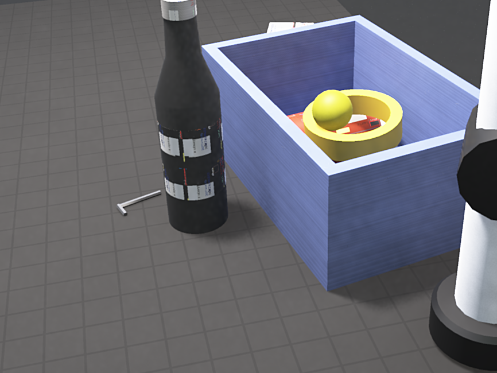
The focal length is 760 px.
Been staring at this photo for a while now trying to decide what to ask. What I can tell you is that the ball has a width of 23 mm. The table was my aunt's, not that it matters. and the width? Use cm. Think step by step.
Physical size ~ 2.3 cm (your figure)
There's nothing to calculate: the width is 2.3 cm.
